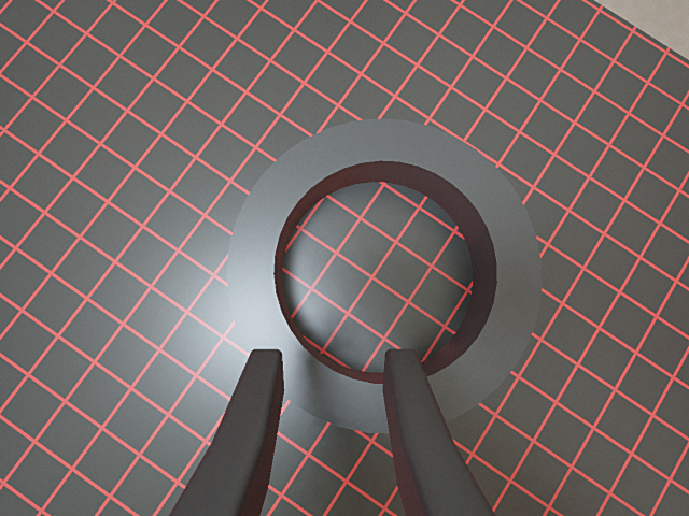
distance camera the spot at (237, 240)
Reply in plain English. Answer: Around 137 mm.
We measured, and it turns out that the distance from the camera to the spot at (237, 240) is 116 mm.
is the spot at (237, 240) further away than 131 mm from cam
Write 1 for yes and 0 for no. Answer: 0
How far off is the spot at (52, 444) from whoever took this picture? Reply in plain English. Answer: That's 127 mm.
